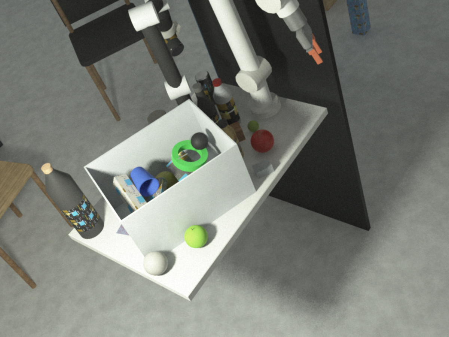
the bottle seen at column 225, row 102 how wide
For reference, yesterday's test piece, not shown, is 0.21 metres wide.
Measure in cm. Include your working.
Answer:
Distance from the camera ~ 208.9 cm
Opposite edges: (216, 105), (233, 98)
Apparent span = sqrt((233 - 216)**2 + (105 - 98)**2) = 18 px
Focal length ~ 610 px
Actual span = distance from the camera * apparent span / focal length = 208.9 * 18 / 610 = 6.2 cm
